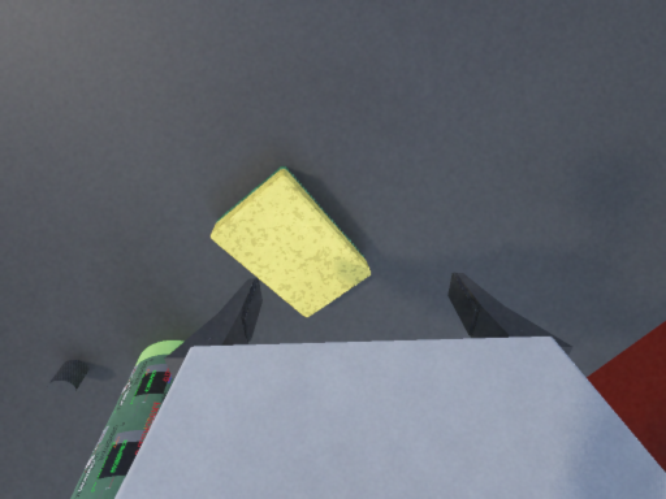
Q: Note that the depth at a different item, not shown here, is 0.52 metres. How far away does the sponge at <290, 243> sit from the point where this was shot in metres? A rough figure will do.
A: 0.21 metres
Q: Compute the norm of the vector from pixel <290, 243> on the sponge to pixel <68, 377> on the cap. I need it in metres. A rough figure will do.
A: 0.22 metres
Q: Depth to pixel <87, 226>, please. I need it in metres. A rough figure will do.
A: 0.21 metres
